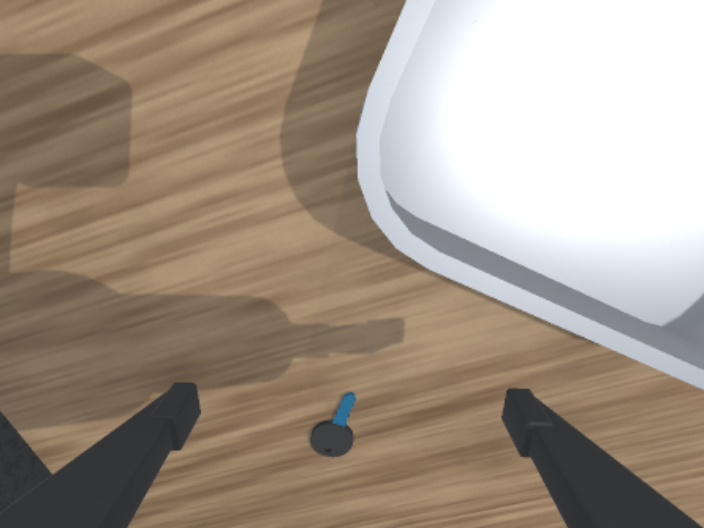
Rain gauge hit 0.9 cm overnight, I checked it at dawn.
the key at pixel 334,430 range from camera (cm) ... 19.2
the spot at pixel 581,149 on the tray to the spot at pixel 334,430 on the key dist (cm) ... 16.8
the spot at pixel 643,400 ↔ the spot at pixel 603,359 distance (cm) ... 3.5
